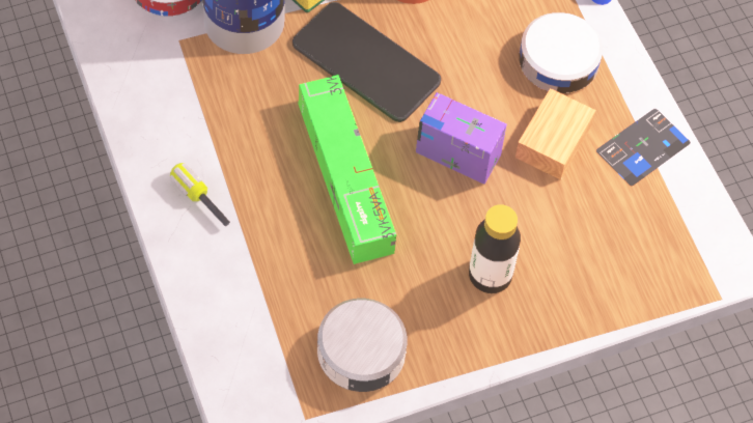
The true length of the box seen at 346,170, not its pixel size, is 20 centimeters.
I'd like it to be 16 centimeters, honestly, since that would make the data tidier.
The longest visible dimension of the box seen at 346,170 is 20 centimeters.
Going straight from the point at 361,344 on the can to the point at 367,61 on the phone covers 34 centimeters.
